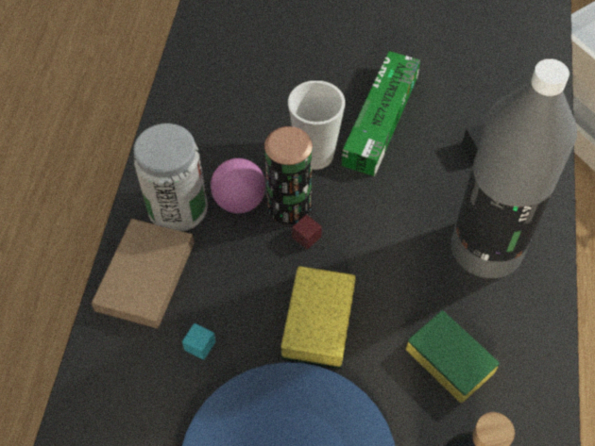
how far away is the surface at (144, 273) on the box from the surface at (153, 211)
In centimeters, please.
7.7
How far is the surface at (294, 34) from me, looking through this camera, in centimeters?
121.7
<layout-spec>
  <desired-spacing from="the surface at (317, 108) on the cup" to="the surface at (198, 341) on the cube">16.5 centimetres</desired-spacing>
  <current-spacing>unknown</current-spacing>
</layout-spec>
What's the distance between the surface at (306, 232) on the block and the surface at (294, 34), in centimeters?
35.2
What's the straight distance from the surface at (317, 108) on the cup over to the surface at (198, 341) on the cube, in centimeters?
33.3
